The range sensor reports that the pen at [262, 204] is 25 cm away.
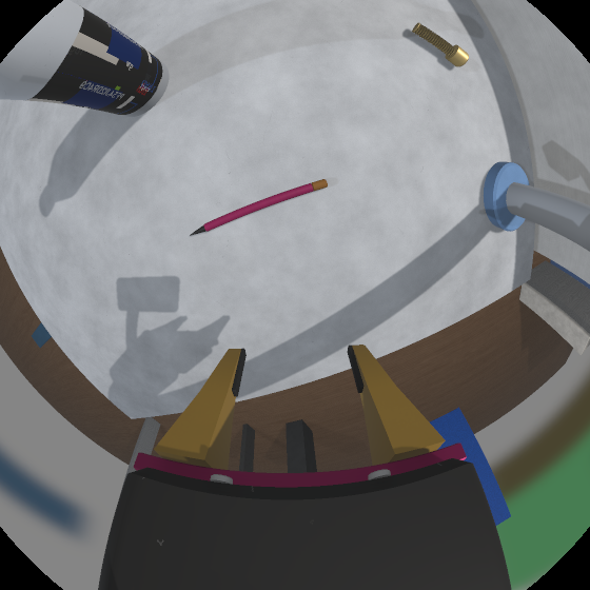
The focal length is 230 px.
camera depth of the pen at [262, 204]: 25 cm.
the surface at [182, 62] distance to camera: 16 cm.
